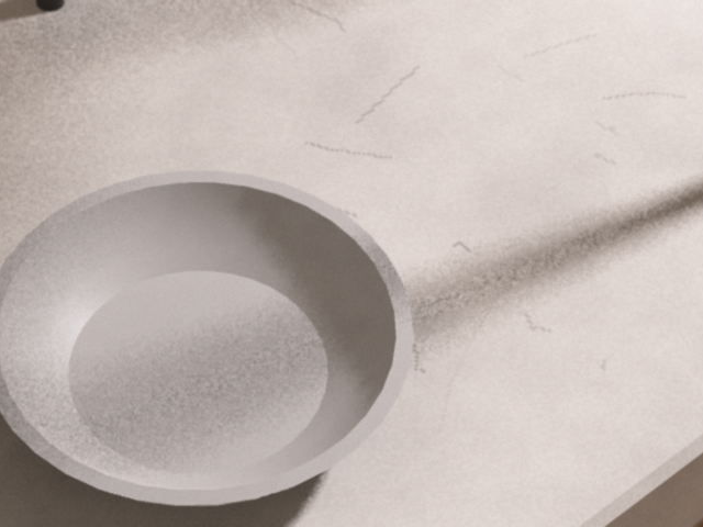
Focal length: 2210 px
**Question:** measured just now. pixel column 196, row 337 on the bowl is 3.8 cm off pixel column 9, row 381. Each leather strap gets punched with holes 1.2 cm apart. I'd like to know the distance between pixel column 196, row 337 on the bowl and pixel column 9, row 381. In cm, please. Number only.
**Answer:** 3.8

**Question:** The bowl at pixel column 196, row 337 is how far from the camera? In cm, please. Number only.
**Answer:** 40.2

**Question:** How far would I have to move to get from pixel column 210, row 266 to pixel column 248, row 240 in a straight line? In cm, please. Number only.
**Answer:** 0.9

